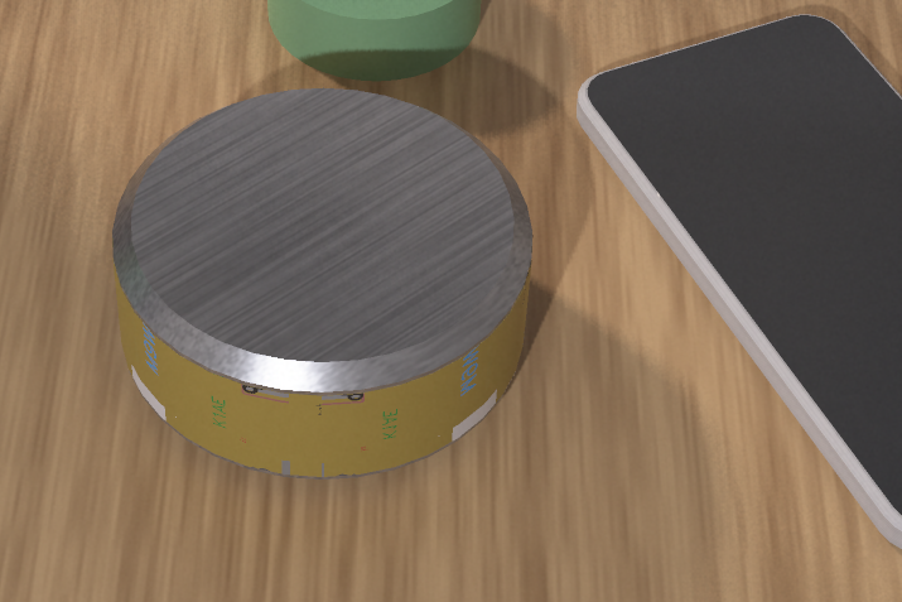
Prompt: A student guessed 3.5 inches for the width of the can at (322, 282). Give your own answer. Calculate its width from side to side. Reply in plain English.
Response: Width-wise, the can at (322, 282) comes in at 3.2 inches.

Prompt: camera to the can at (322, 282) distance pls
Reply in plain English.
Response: In camera coordinates, the can at (322, 282) has a depth of 17 inches.

